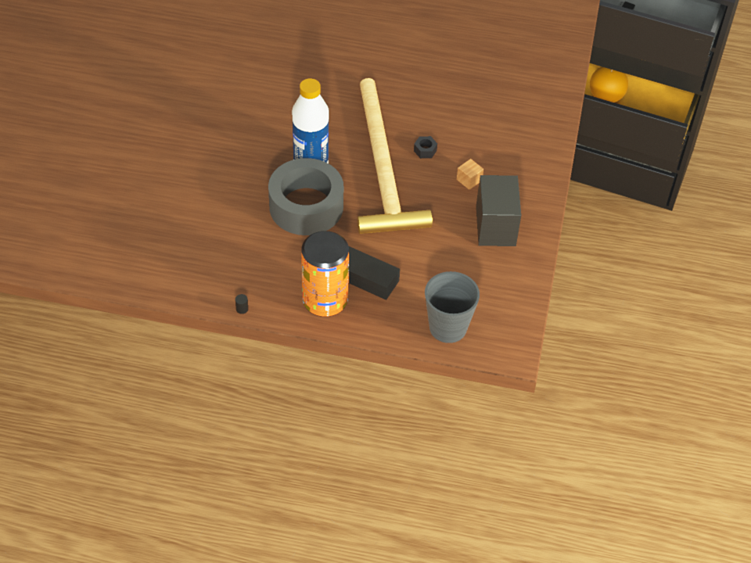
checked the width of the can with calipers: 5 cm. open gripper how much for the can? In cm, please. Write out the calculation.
True size ≈ 5.0 cm (as stated)
No estimate is needed, so the answer is 5.0 cm.
